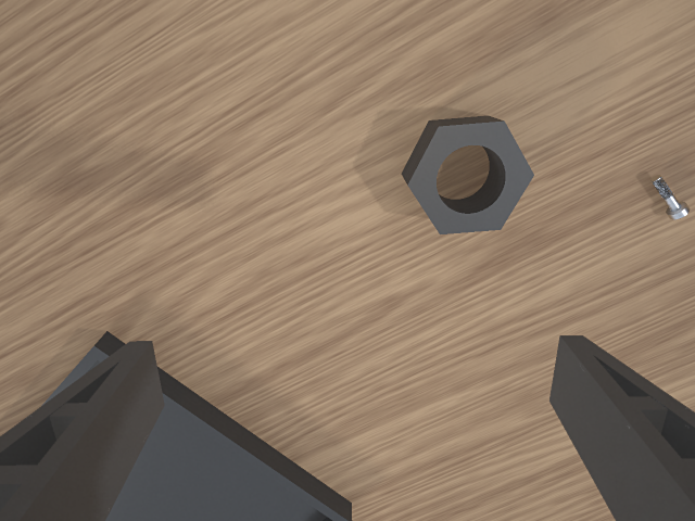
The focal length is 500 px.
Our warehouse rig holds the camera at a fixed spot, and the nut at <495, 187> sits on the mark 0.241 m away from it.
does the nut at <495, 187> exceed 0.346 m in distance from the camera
nope
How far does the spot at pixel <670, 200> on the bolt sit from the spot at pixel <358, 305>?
0.17 m
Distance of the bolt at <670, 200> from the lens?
0.255 m
